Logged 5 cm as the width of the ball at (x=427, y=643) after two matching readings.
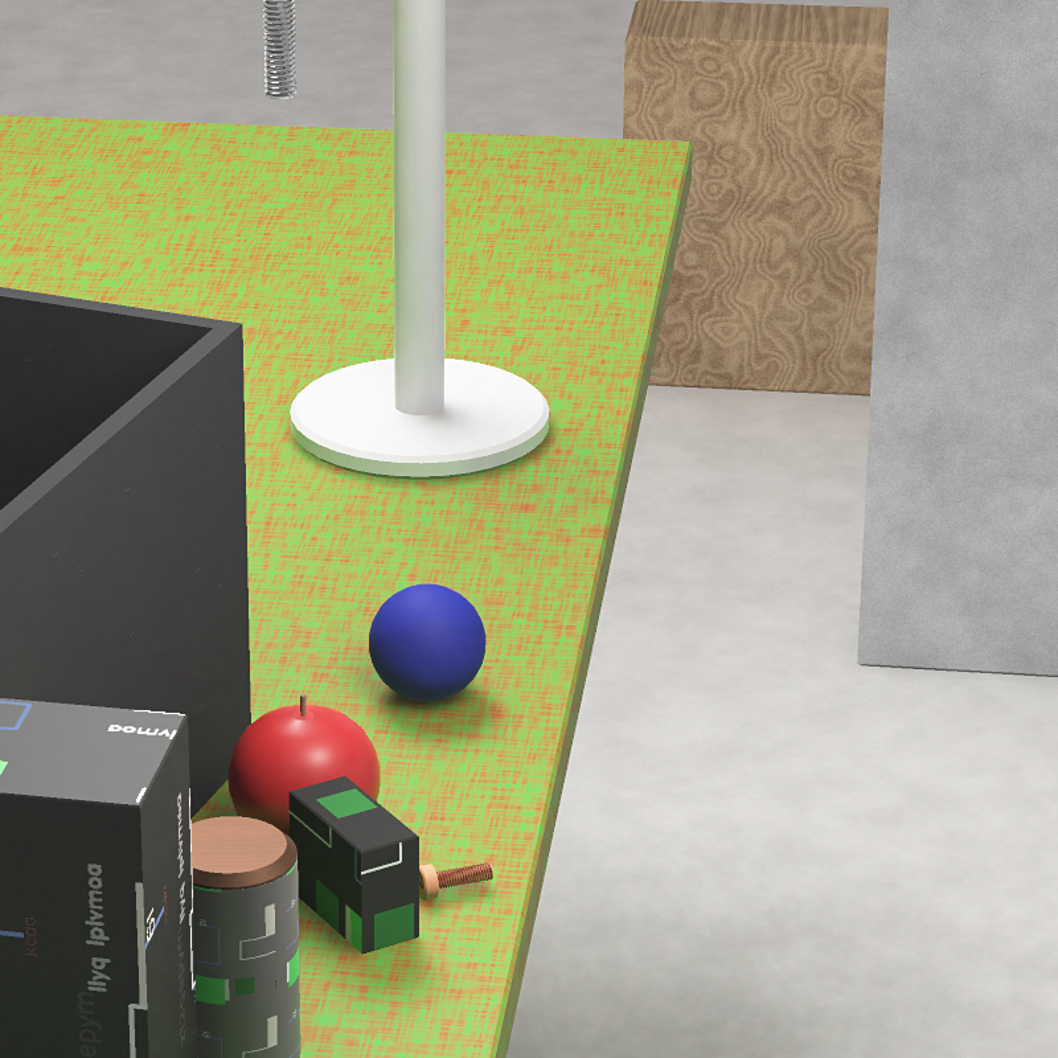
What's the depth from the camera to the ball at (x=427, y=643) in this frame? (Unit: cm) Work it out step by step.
True size = 5.0 cm, as given
Edges: (369, 643), (484, 643)
Size in pixels = 484 − 369 = 115 px
Focal length ≈ 4130 px
Depth = focal length × true size / size in pixels = 4130 × 5.0 / 115 = 179.6 cm
